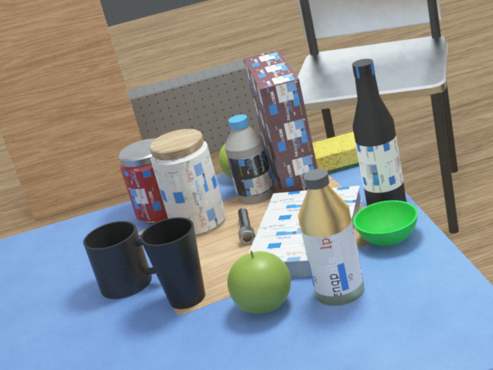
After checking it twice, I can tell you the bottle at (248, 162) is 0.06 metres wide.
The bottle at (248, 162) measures 0.06 metres across.
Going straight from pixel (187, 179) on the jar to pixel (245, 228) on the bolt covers 0.11 metres.
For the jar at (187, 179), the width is 0.08 metres.
